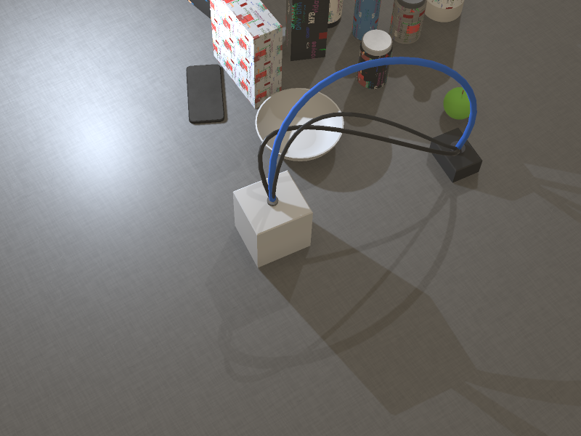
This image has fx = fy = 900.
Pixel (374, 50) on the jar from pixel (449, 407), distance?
about 70 cm
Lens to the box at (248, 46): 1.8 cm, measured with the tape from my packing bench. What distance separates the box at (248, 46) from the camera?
I think there's been a mix-up: it looks like 169 cm, not 1.8 cm.
